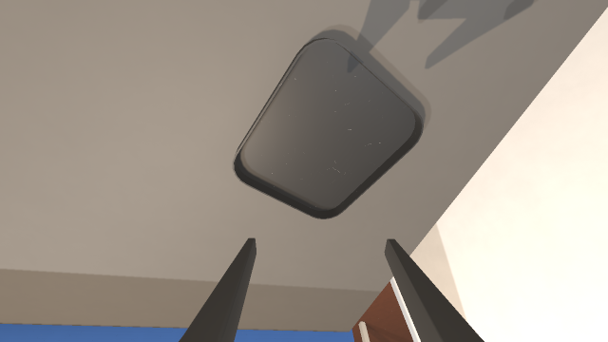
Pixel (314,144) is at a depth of 12.4 inches.
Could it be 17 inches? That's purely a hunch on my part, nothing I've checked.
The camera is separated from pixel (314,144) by 12.4 inches.
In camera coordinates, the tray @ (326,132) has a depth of 12 inches.
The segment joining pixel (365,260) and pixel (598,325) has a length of 15.1 inches.
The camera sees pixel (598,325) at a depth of 14.4 inches.
